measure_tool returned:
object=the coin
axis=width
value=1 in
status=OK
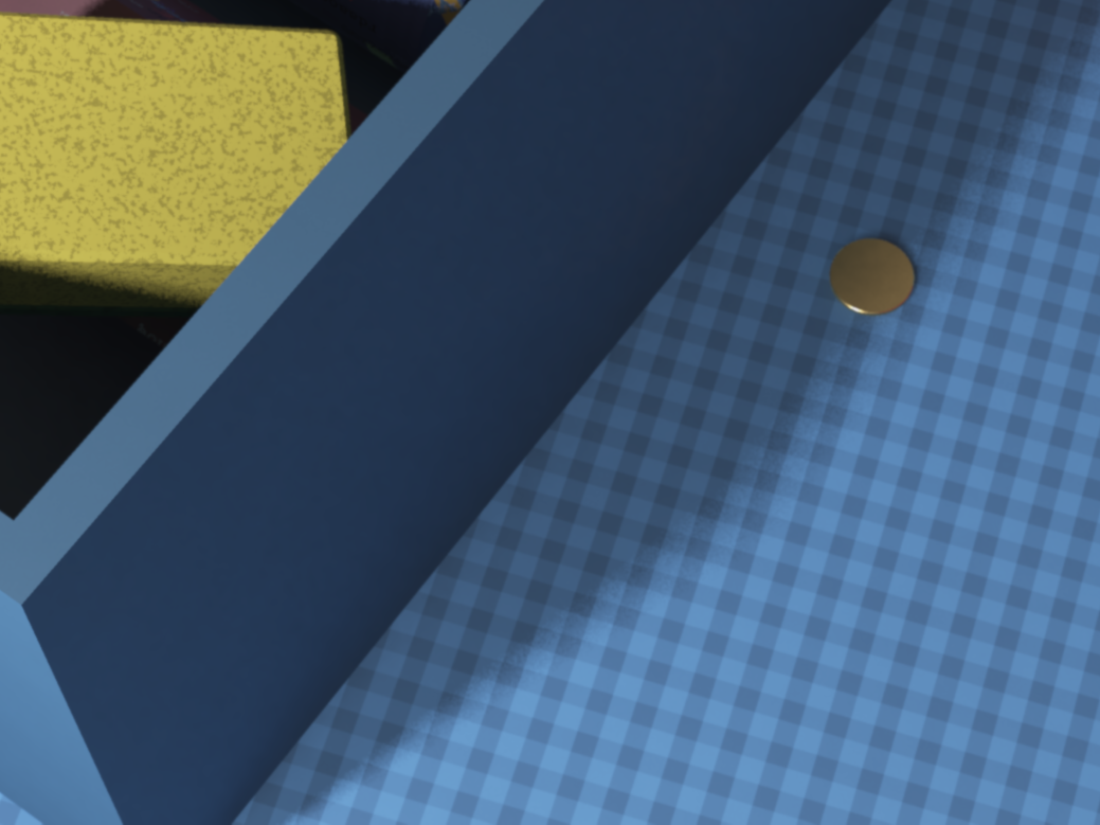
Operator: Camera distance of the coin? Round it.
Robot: 36 in
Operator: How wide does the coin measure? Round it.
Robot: 1 in
